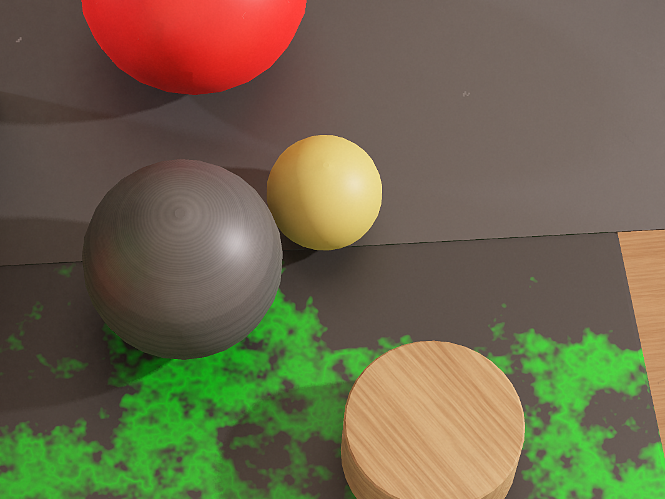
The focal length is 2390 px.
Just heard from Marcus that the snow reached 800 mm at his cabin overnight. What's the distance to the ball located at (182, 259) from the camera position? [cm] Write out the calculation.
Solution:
True span: about 6.5 cm
Edge pixels: (83, 271), (281, 247)
Span in pixels = sqrt((281 - 83)^2 + (271 - 247)^2) = 199 px
Distance = focal length * true span / span in pixels = 2390 * 6.5 / 199 = 78.1 cm
